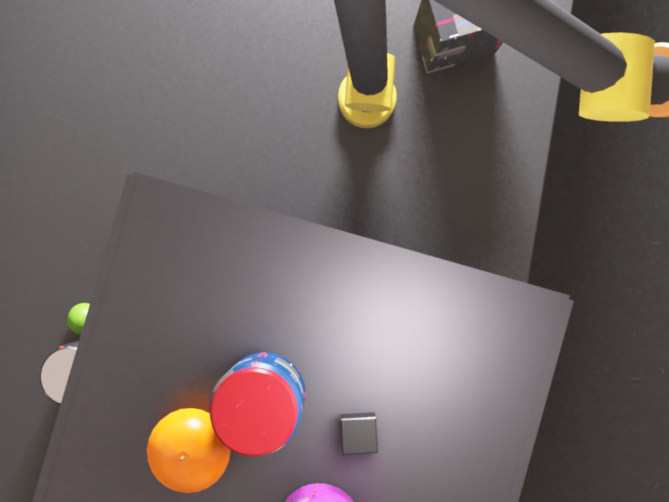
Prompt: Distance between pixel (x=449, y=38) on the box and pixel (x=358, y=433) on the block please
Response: approx. 20.7 inches

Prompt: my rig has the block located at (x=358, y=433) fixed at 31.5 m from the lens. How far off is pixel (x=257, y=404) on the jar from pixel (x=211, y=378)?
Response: approx. 5.2 inches

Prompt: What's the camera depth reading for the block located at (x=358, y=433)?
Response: That 31.5 m doesn't fit this picture. I'd estimate 31.5 inches.

